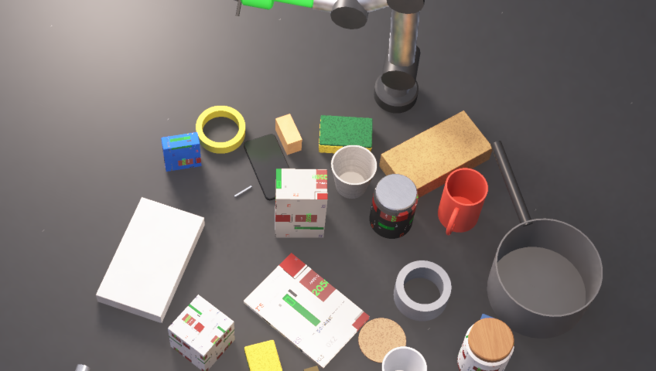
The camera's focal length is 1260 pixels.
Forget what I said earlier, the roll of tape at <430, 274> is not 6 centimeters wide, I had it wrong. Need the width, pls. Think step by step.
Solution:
Depth ~ 236.6 cm
Edges: (395, 284), (448, 297)
Apparent size = sqrt((448 - 395)**2 + (297 - 284)**2) = 55 px
True size = depth * apparent size / focal length = 236.6 * 55 / 1260 = 10.3 cm
